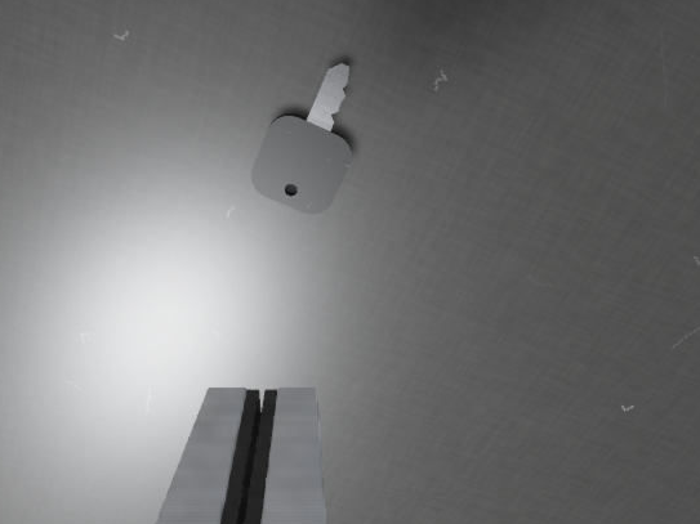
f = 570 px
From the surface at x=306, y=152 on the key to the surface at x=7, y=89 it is 8.9 cm.
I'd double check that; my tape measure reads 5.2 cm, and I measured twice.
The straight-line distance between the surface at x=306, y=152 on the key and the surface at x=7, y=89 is 5.2 cm.
